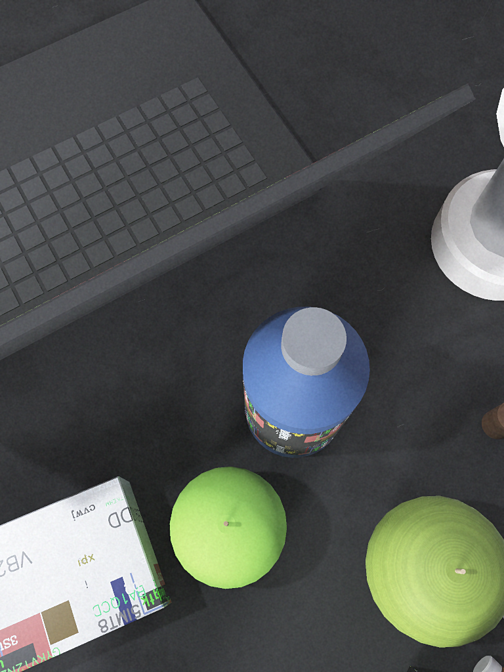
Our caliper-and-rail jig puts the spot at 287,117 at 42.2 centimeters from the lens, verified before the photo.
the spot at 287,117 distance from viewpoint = 42.2 centimeters
